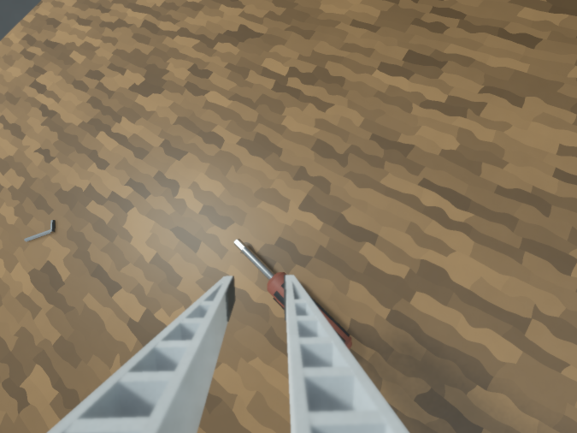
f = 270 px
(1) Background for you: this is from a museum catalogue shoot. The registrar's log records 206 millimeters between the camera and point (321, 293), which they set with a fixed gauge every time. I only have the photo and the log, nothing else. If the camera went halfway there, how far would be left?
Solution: 103 millimeters.
